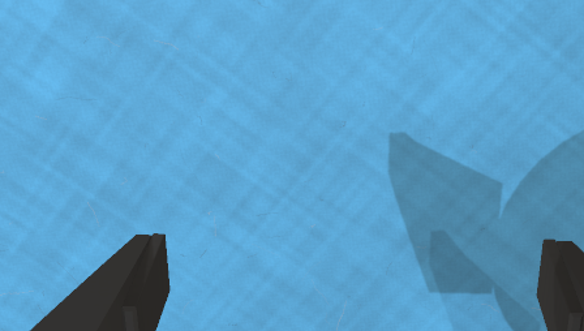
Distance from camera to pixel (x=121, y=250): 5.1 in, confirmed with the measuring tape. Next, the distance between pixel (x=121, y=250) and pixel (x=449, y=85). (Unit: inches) 5.8
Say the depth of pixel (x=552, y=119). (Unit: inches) 10
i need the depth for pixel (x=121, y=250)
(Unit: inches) 5.1
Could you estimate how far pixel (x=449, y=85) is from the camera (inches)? 9.9
